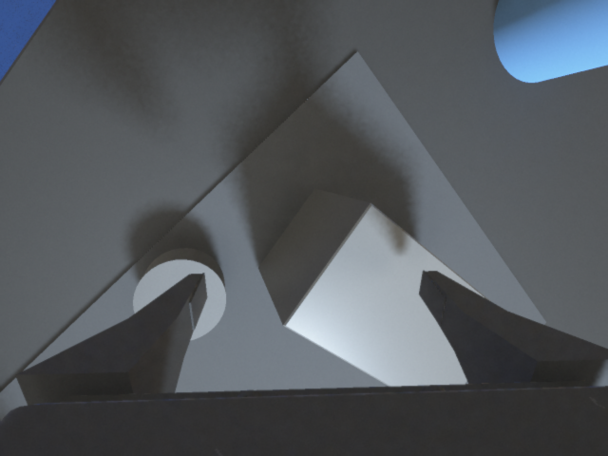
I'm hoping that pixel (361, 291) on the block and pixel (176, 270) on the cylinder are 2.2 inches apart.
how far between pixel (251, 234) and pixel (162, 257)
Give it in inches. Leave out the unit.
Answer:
1.9
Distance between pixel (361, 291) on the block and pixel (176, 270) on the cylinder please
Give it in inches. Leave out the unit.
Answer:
3.6
